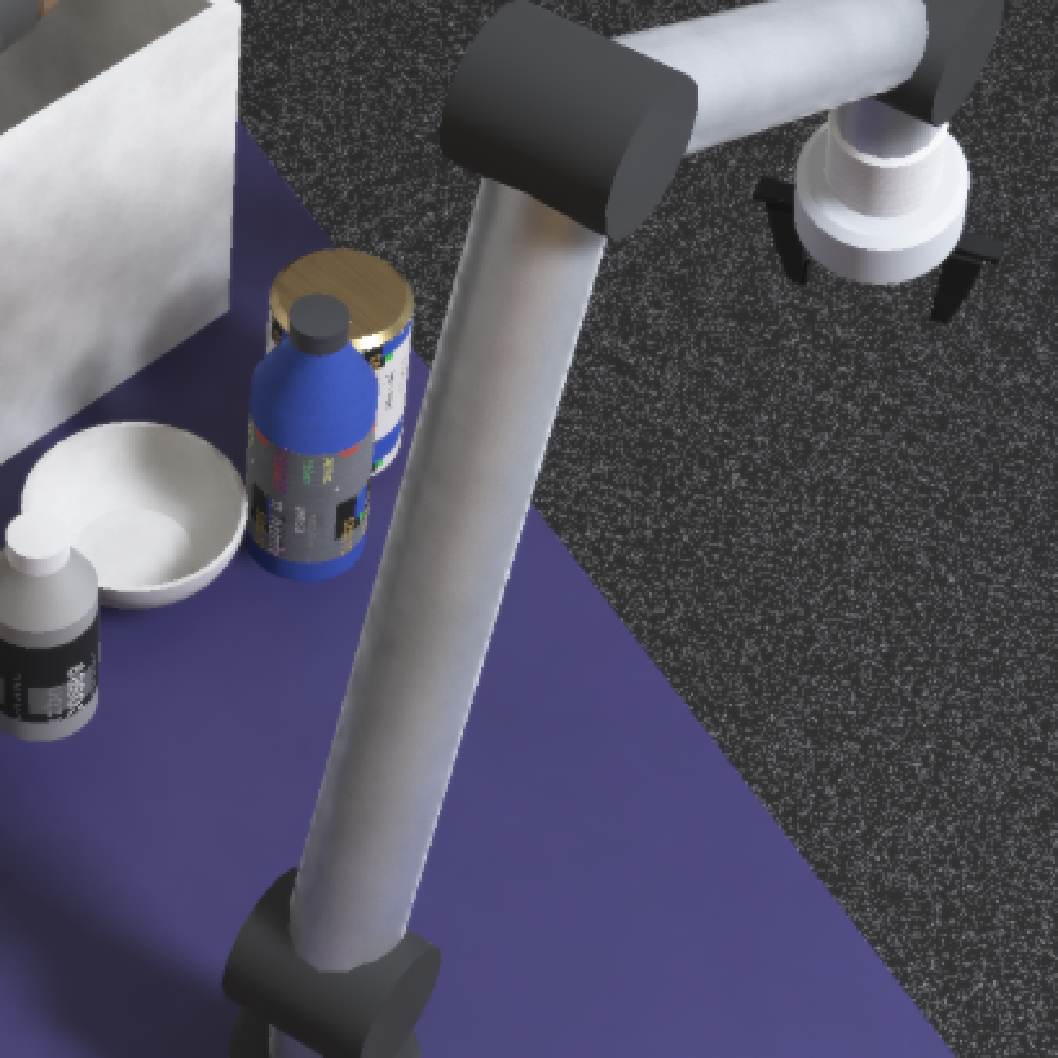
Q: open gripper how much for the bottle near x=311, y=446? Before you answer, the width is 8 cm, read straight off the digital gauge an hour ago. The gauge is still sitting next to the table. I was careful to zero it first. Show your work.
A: Actual size ≈ 8.0 cm (as stated)
So the width is 8.0 cm.
